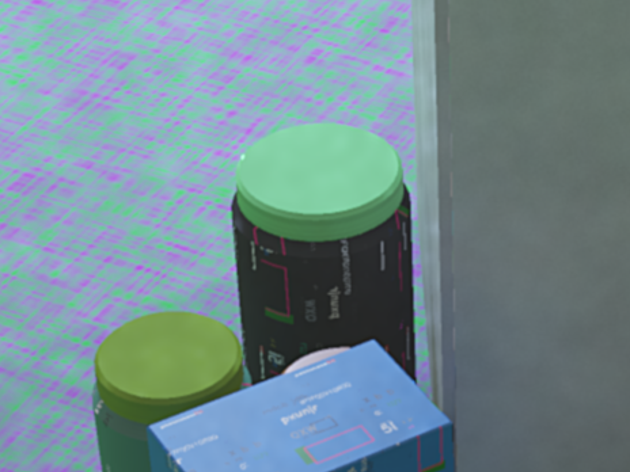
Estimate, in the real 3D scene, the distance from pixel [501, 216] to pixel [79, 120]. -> Looks like 48 cm.
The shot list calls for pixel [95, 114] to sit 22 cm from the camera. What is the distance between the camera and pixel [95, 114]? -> The camera is 139.6 cm from pixel [95, 114].
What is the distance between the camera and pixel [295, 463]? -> Looks like 88.5 cm.
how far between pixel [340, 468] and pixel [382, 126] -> About 51.2 cm apart.
